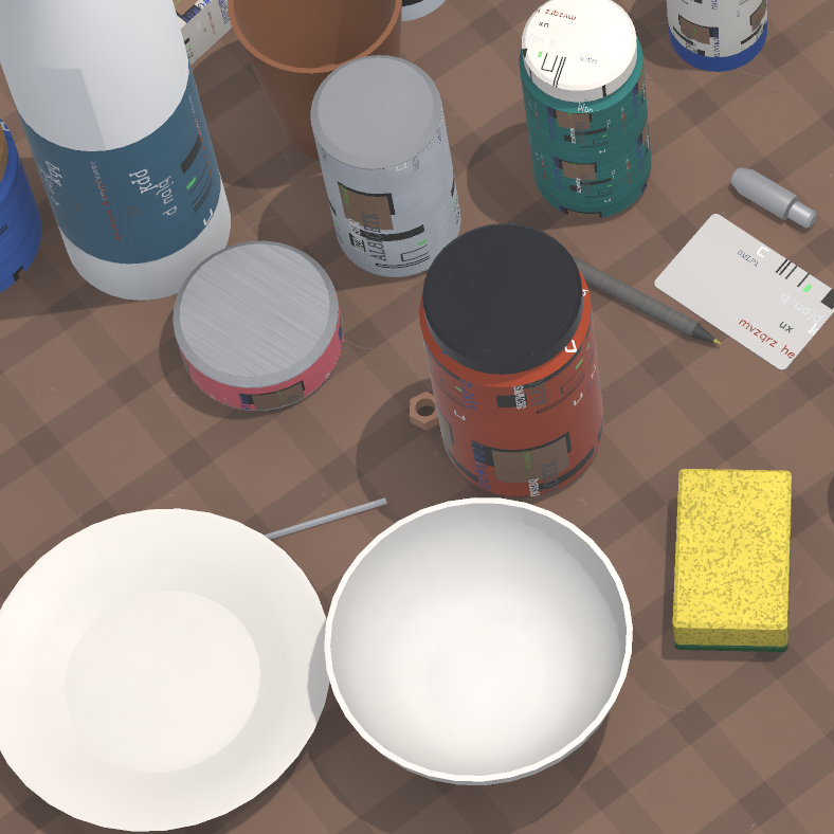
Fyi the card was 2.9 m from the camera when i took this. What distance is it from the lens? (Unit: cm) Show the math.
Distance ≈ 290.0 cm (given)
So the depth is 290.0 cm.
